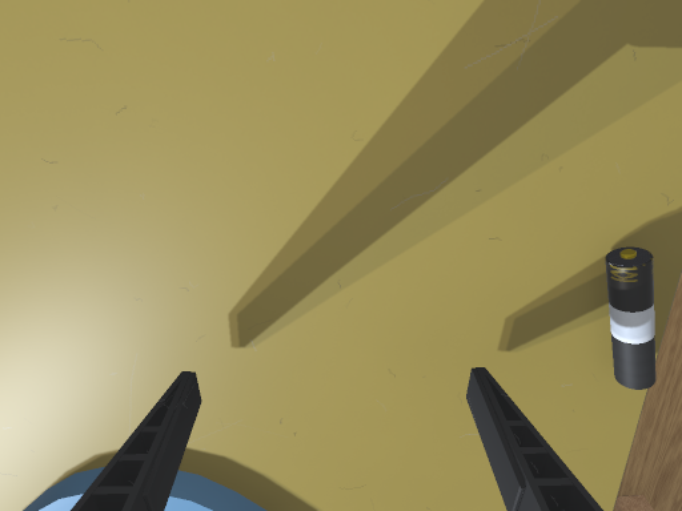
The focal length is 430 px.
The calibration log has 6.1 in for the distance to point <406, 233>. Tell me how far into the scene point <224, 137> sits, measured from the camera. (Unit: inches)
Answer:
Approx. 5.5 in.
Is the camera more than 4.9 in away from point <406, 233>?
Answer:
Yes.
